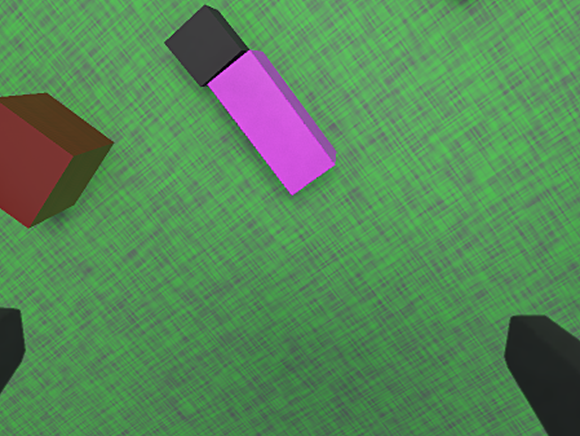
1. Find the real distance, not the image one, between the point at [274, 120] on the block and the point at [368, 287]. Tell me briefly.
I get 14.7 centimeters.
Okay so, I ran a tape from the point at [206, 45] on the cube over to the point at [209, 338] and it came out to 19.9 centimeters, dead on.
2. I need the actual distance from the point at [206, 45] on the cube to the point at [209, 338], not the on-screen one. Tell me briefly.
It comes to 19.9 centimeters.
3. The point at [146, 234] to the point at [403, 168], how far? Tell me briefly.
I get 17.5 centimeters.
